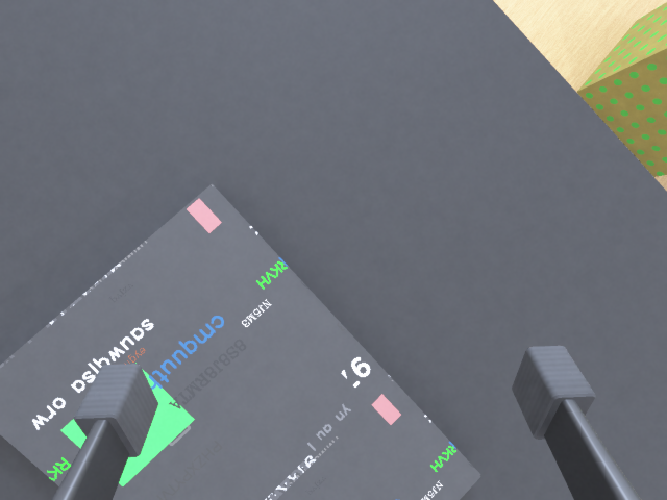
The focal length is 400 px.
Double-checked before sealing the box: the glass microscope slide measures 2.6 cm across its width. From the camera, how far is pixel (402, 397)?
22.7 cm
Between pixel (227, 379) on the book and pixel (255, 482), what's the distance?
5.8 cm
